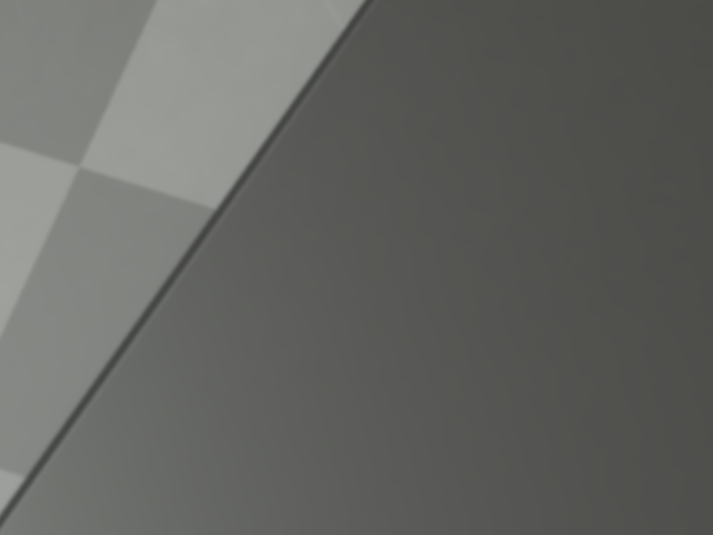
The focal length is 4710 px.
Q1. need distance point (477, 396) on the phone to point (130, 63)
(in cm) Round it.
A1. 7 cm

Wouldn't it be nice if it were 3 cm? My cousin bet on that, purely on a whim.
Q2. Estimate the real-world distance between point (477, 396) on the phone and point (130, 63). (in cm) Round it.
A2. 7 cm

